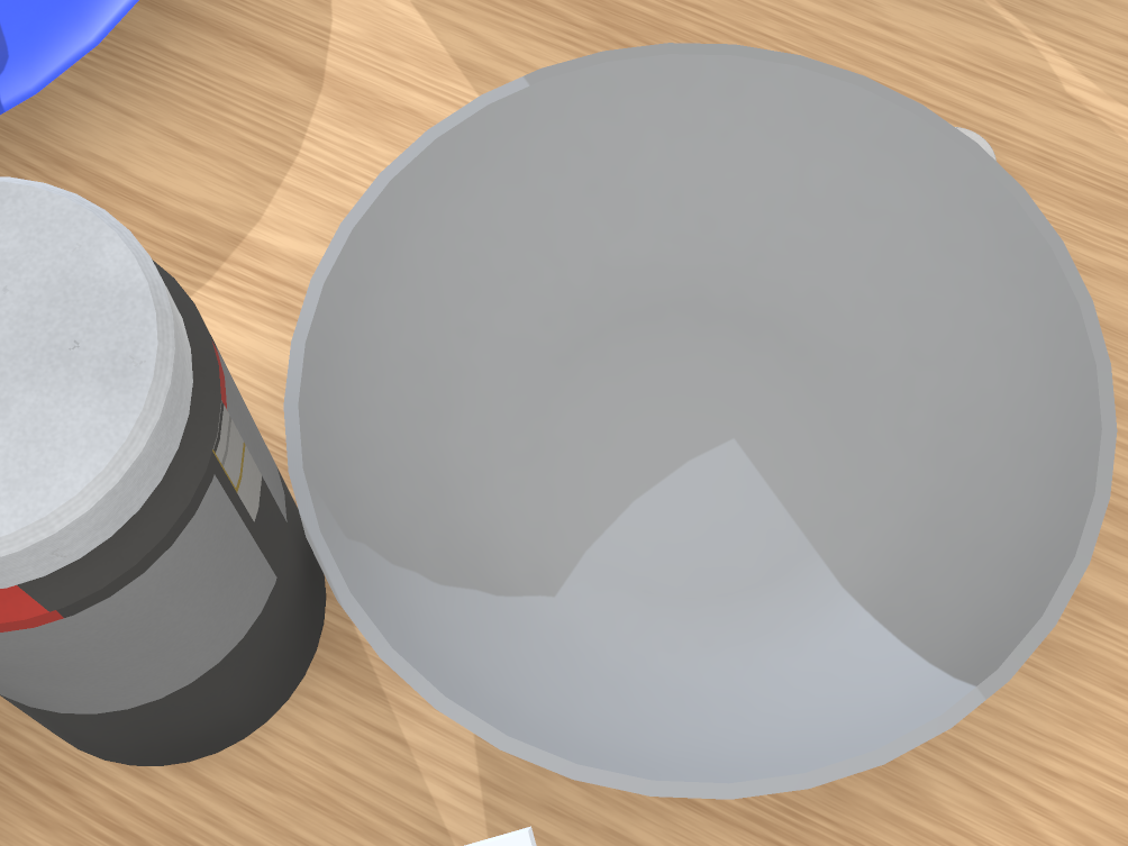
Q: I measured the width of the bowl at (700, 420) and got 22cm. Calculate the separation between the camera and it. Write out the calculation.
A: Real span ≈ 22.0 cm, as given
Edges: (306, 297), (1094, 546)
Apparent span = sqrt((1094 - 306)^2 + (546 - 297)^2) = 826 px
Focal length ≈ 1610 px
Distance = focal length * real span / apparent span = 1610 * 22.0 / 826 = 42.9 cm
